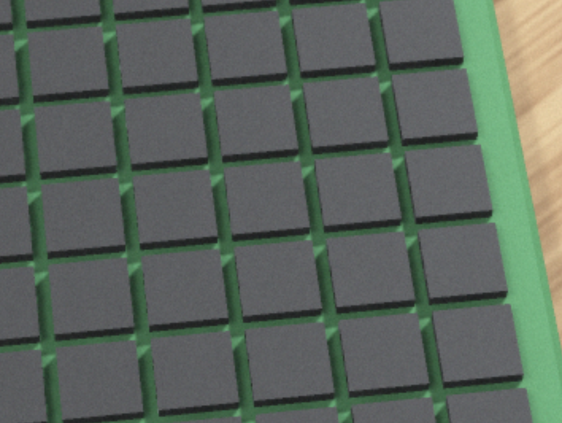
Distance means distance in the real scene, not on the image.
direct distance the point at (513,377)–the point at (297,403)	43 mm
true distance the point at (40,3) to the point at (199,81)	39 mm
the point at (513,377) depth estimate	548 mm
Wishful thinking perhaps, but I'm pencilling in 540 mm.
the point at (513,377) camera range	548 mm
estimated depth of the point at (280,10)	593 mm
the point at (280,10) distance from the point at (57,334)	93 mm
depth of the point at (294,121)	579 mm
